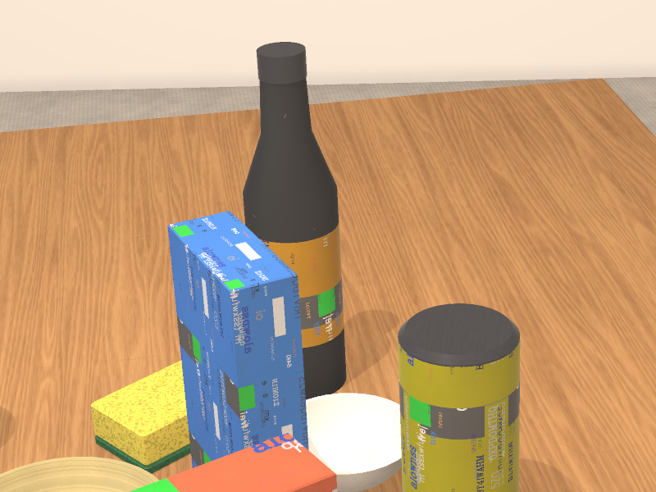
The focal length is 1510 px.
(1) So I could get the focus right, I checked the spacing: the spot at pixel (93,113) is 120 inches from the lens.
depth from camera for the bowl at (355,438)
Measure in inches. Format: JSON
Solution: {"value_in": 33.8}
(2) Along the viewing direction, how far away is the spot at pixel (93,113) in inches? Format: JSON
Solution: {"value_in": 120}
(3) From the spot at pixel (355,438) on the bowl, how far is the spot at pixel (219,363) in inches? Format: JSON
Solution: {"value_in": 6.3}
